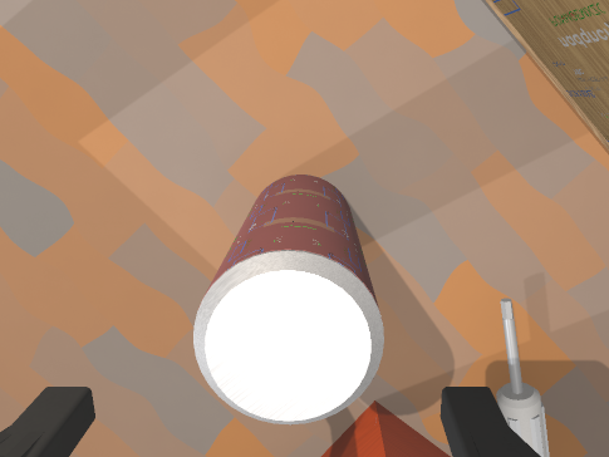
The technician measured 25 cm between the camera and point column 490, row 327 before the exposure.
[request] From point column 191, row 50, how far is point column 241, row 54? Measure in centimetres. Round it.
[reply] 2 cm
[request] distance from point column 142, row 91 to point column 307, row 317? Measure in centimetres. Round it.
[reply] 15 cm
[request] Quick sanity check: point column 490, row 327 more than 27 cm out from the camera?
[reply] nope
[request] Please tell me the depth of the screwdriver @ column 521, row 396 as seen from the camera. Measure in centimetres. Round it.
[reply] 24 cm
